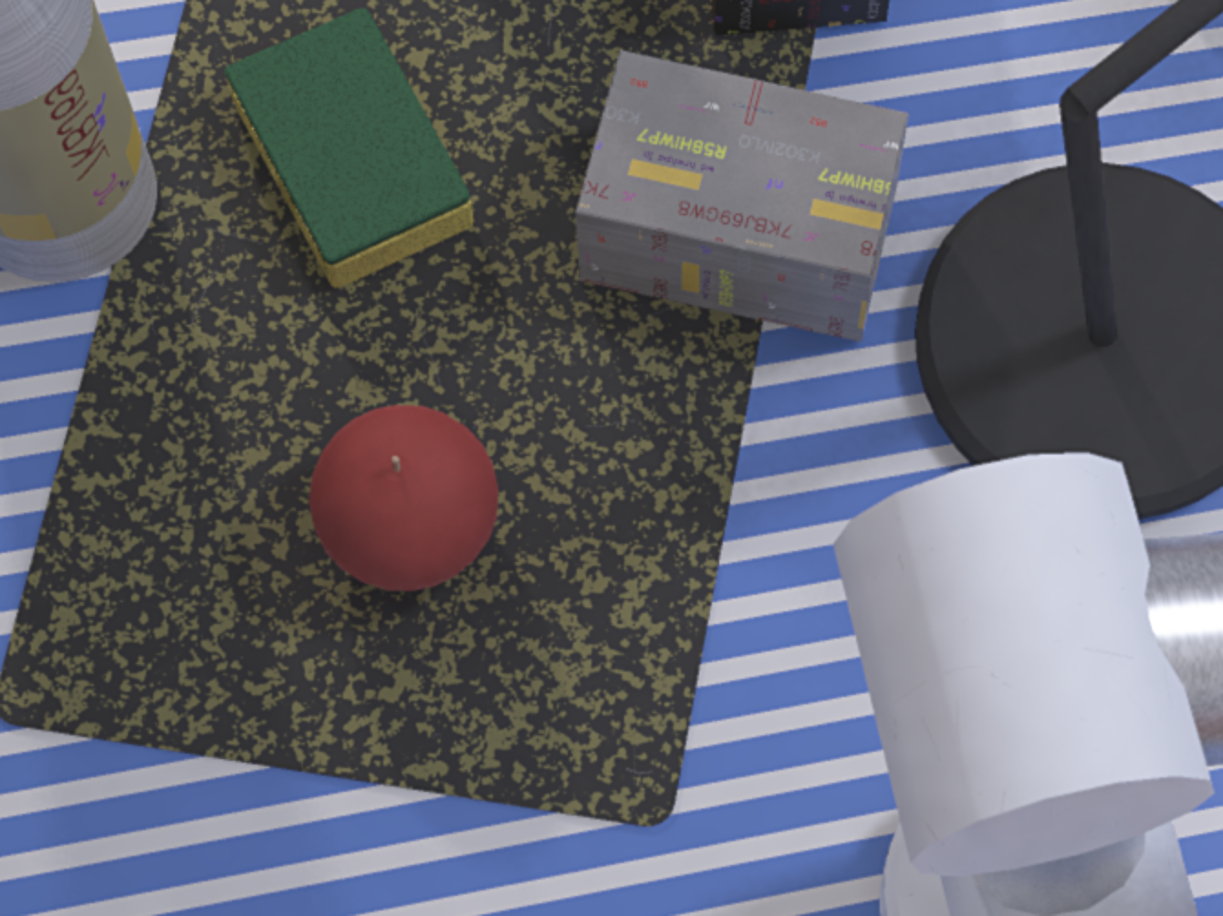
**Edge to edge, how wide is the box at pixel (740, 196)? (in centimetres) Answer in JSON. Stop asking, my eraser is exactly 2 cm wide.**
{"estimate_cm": 11.7}

